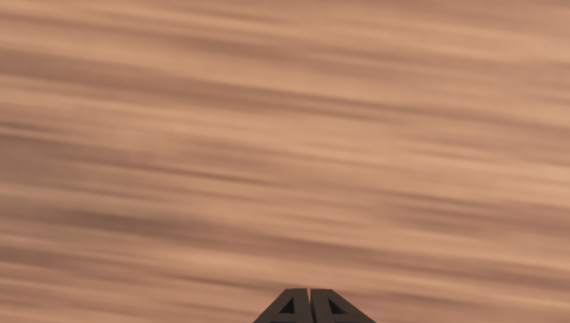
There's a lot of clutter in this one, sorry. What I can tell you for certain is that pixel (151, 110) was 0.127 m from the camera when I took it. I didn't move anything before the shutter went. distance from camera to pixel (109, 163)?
0.131 m

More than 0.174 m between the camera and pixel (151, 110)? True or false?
false

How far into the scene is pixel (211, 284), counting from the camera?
0.14 m

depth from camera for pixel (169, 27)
0.121 m

